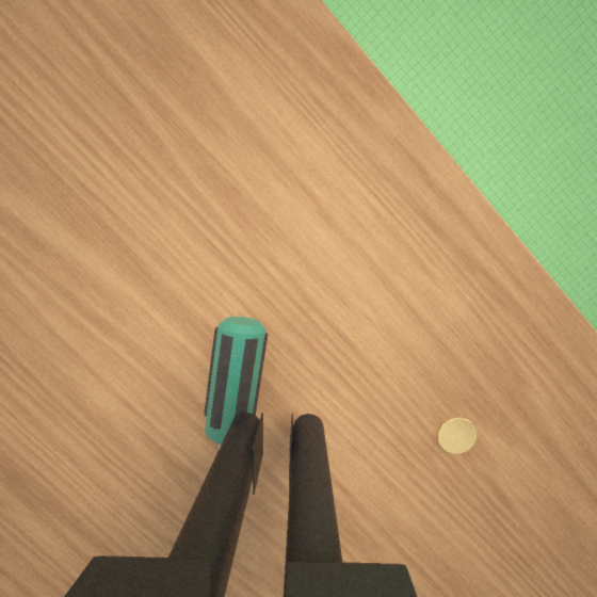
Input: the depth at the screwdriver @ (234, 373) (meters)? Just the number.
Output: 0.111
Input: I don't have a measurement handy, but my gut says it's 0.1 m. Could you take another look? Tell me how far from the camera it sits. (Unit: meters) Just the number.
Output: 0.111
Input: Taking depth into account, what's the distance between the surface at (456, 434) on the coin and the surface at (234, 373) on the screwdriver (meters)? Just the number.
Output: 0.12
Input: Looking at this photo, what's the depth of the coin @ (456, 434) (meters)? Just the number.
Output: 0.135
